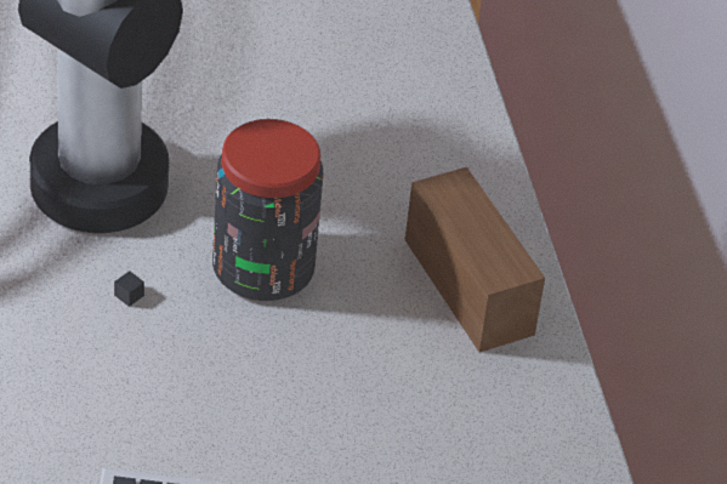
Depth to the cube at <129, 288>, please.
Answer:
roughly 1.97 metres
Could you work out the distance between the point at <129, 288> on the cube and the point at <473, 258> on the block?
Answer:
roughly 0.26 metres
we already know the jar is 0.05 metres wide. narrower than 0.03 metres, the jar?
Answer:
no
